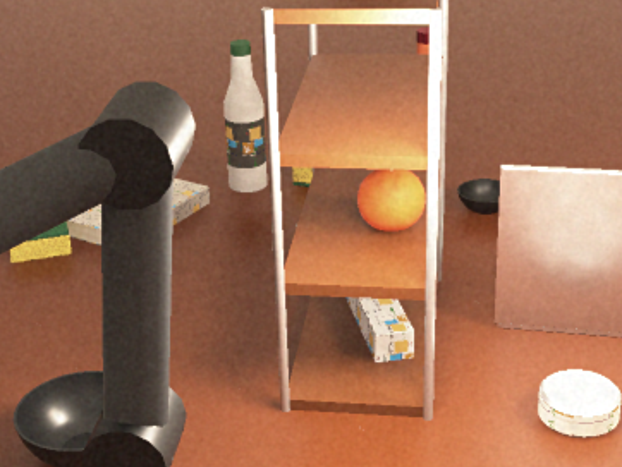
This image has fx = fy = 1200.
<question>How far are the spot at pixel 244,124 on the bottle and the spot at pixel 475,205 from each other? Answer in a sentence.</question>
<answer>My estimate is 36.4 centimetres.</answer>
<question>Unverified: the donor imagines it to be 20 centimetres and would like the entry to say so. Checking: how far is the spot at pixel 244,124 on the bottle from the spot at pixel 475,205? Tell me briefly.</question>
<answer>About 36.4 centimetres, straight-line.</answer>
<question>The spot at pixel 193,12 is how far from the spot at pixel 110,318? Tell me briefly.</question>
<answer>Around 194.4 centimetres.</answer>
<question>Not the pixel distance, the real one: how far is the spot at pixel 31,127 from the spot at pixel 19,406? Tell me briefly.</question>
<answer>Roughly 96.7 centimetres.</answer>
